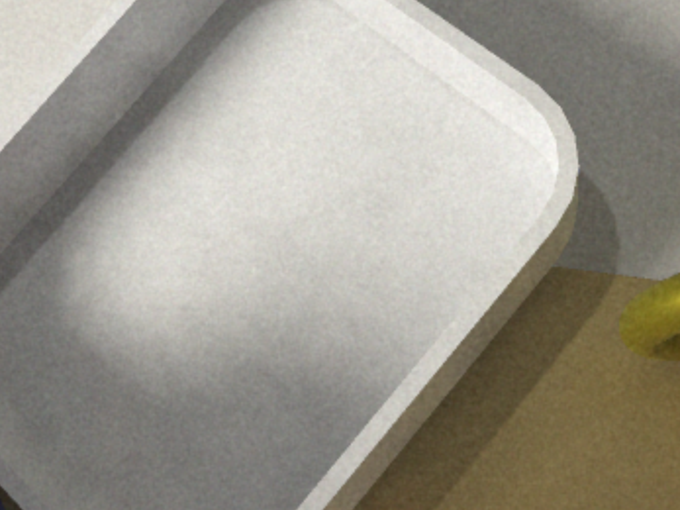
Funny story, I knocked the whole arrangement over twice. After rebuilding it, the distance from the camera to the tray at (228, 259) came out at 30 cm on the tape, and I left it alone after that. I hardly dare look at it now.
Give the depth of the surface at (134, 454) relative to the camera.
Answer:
29.2 cm
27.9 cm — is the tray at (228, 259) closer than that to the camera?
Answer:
No
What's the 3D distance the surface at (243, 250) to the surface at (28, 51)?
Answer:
11.5 cm
